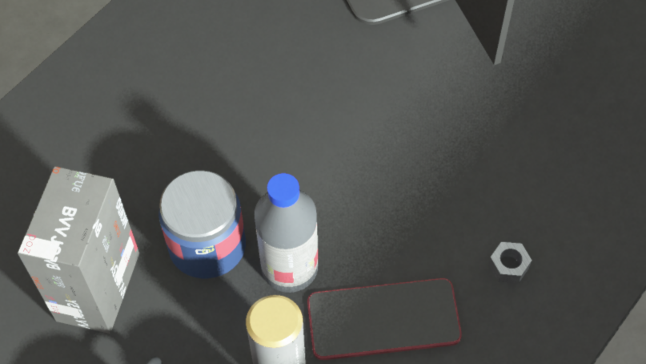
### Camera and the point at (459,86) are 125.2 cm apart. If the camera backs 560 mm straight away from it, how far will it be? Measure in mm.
1812

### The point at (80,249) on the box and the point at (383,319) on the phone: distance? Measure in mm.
309

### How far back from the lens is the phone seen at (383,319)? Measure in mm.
1104

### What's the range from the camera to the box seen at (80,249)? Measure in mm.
981

